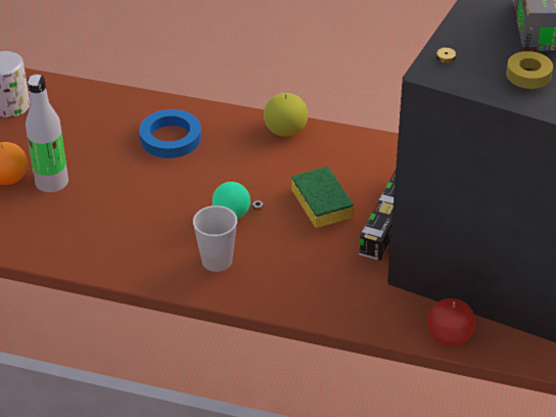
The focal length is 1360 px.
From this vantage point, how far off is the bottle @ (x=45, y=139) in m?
Approximately 2.4 m

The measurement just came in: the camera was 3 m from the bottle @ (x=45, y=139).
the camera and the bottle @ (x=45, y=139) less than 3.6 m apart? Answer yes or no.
Yes

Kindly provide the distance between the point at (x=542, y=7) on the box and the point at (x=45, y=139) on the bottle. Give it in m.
Approximately 1.1 m

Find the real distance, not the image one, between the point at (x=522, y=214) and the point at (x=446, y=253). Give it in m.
Approximately 0.2 m

